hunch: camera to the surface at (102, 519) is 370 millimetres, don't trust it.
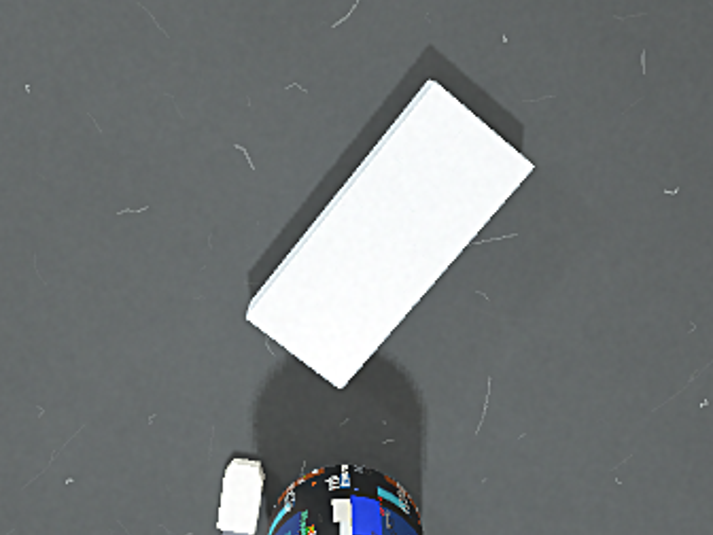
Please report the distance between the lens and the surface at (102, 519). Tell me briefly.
Close to 377 millimetres.
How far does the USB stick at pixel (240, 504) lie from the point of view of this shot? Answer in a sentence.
The camera is 368 millimetres from the USB stick at pixel (240, 504).
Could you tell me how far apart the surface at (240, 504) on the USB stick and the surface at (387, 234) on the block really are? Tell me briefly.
Approximately 133 millimetres.
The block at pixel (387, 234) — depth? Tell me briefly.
326 millimetres from the camera.
